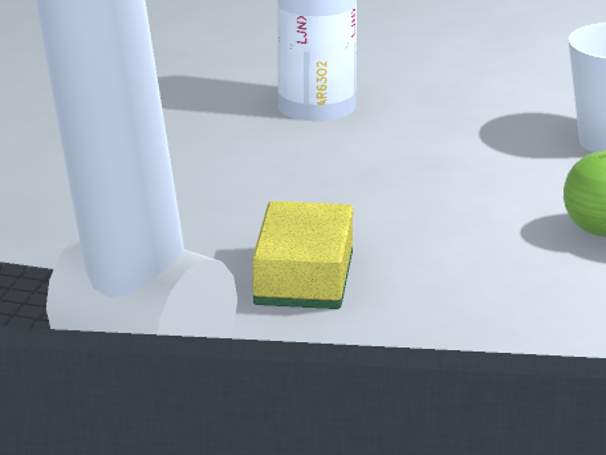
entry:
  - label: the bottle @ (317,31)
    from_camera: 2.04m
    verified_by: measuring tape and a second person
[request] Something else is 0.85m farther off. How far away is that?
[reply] 2.89m.
